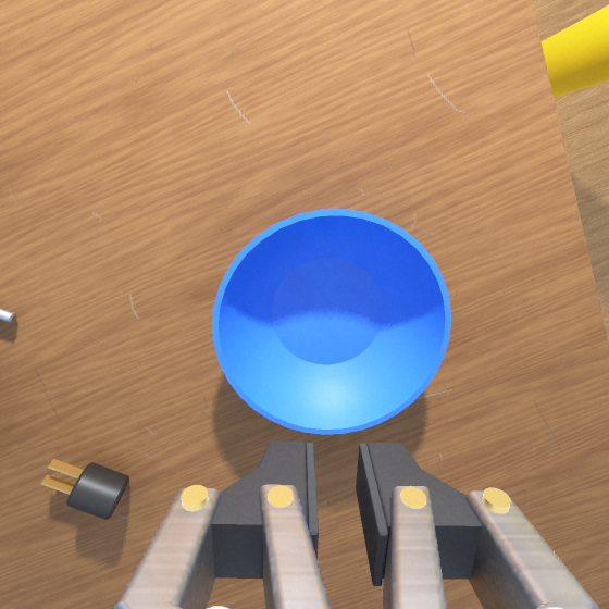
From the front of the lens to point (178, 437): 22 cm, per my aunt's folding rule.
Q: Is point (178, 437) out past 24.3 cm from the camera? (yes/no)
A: no
